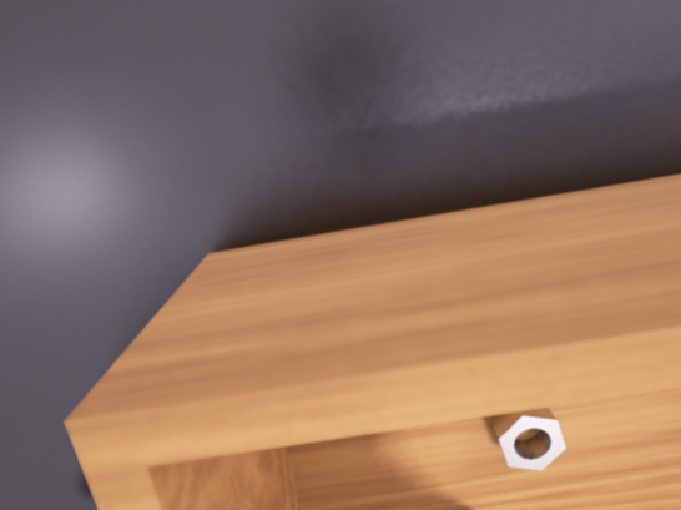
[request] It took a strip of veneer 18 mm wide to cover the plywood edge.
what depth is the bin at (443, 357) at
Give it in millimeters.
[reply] 54 mm
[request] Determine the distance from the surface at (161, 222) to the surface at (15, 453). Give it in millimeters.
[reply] 70 mm
